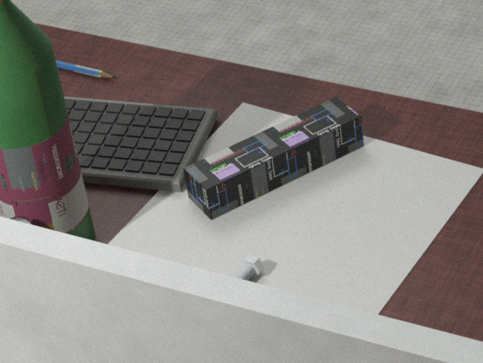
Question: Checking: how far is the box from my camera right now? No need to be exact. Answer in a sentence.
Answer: The distance between the lens and the box is 5 feet.

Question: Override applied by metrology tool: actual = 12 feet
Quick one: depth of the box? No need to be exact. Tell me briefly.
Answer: The depth at the box is 12 feet.

